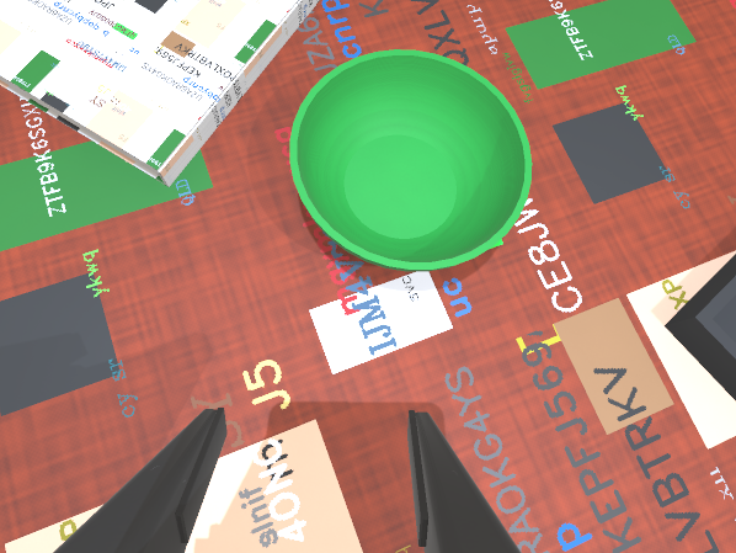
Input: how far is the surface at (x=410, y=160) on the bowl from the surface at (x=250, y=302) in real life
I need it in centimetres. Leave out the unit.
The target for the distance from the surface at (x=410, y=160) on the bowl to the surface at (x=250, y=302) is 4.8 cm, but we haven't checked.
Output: 9.9
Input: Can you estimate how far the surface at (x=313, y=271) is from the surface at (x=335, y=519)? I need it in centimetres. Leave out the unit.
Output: 10.1
